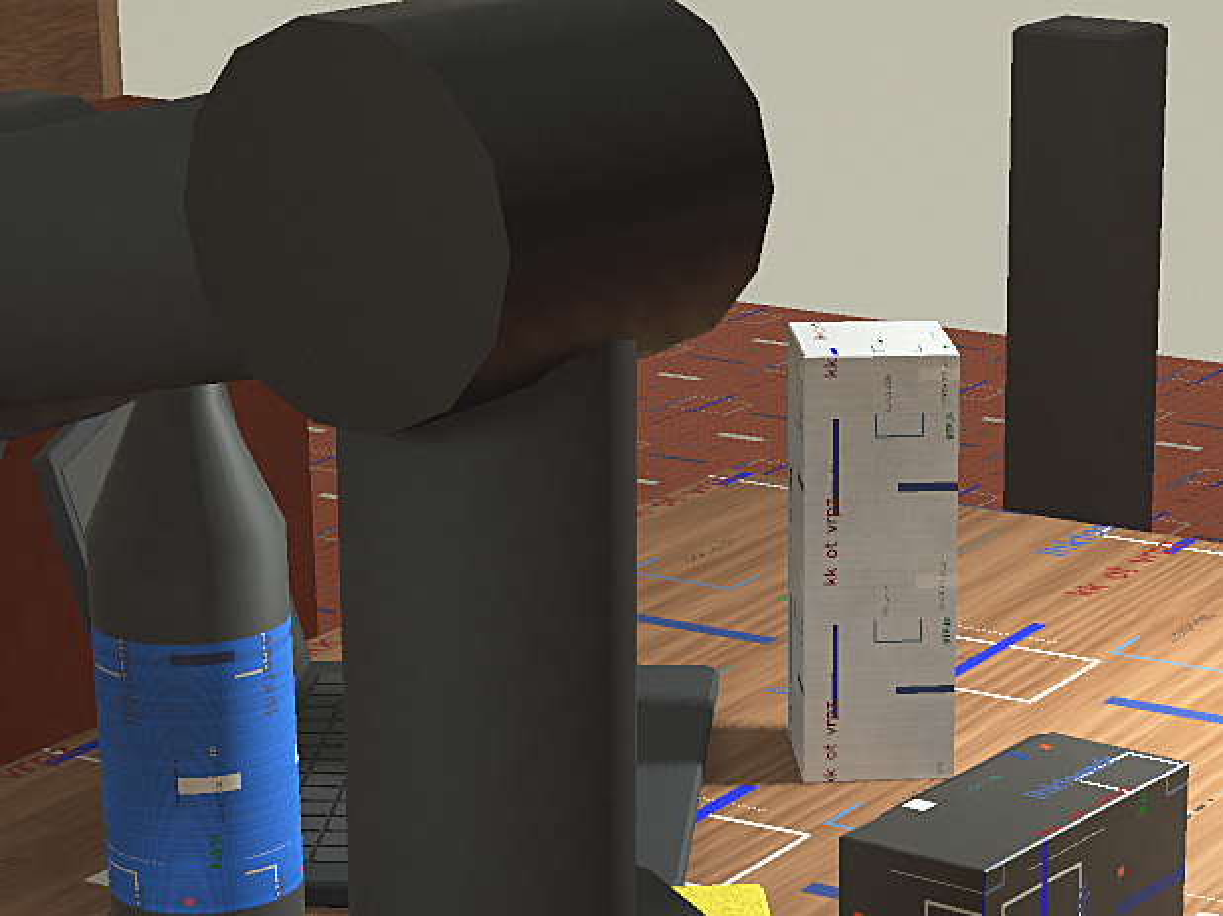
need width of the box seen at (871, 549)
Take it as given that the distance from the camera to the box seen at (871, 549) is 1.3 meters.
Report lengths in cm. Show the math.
Depth = 130.0 cm (given)
Opposite edges: (788, 551), (956, 551)
Span in the image = 956 - 788 = 168 px
Focal length ≈ 3560 px
Real span = depth * span in the image / focal length = 130.0 * 168 / 3560 = 6.1 cm
